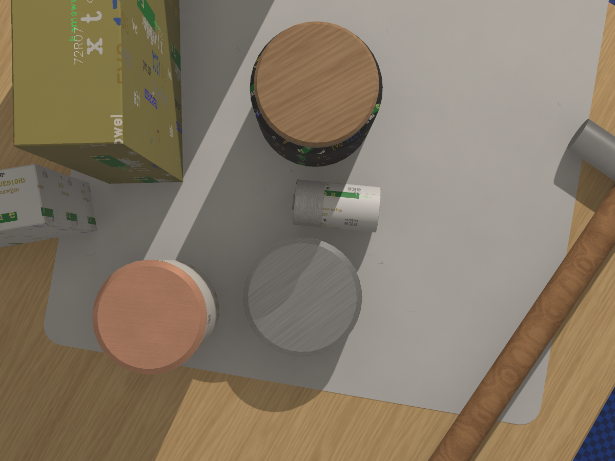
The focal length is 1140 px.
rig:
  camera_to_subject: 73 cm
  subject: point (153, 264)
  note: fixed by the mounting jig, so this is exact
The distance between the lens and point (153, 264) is 73 cm.
